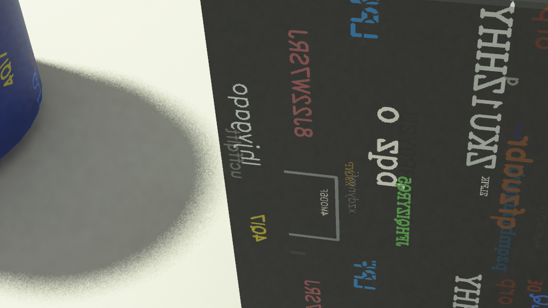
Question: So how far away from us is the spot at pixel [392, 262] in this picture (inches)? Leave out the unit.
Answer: 9.5

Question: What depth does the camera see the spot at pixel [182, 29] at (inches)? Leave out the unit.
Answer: 15.6

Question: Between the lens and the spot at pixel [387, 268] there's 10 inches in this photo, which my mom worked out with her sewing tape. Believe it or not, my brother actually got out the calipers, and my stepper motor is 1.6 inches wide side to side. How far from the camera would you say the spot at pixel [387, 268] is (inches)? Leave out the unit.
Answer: 10

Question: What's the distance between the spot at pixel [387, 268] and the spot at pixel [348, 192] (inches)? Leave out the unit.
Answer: 1

